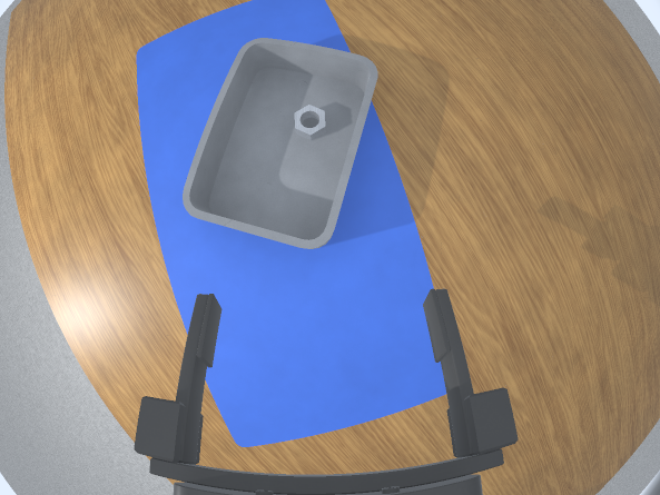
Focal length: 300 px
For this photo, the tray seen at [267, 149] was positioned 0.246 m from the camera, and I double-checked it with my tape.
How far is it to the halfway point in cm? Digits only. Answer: 12.3
